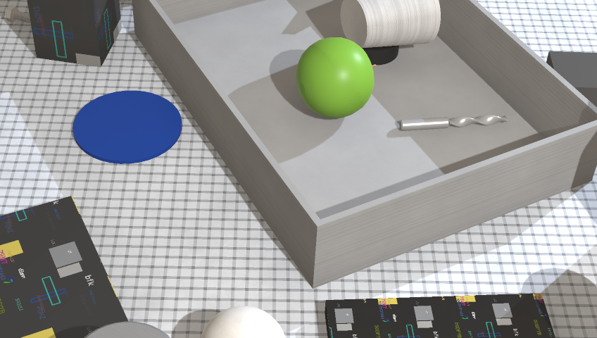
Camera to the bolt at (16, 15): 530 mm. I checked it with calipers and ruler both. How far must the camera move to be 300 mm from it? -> It works out to 230 mm.
